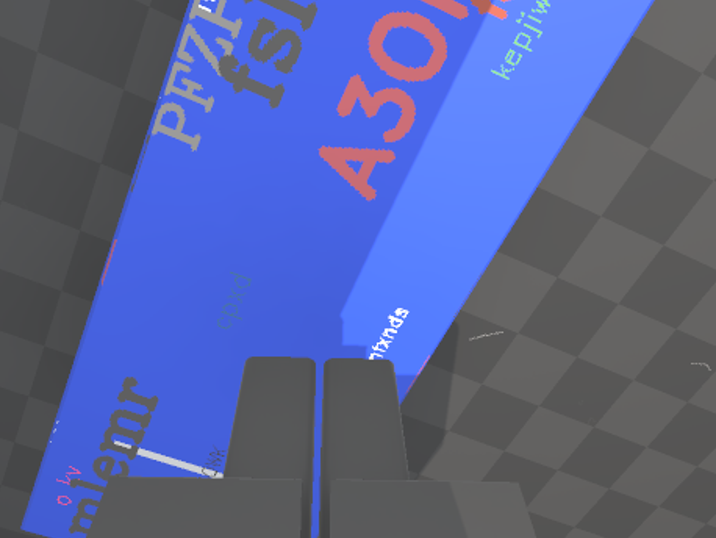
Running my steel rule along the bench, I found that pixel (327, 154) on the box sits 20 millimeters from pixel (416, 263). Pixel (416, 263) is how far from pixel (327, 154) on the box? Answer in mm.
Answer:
20 millimeters
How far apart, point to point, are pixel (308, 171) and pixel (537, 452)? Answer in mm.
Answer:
Approximately 111 millimeters
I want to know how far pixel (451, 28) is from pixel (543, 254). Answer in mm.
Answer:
Approximately 71 millimeters
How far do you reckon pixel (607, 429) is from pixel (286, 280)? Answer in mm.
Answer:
Approximately 106 millimeters
